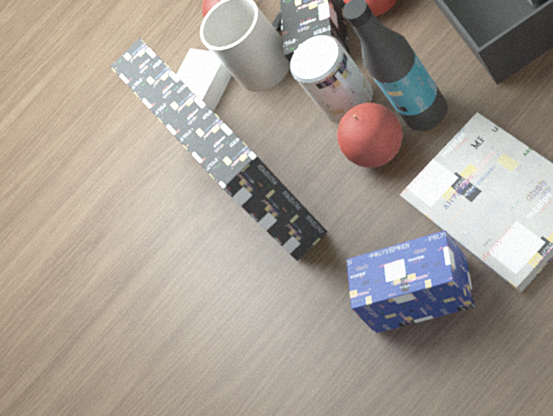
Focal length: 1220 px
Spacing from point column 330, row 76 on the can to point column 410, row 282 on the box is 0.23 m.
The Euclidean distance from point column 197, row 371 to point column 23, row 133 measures 0.43 m.
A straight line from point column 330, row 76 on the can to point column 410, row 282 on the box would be 0.23 m long.
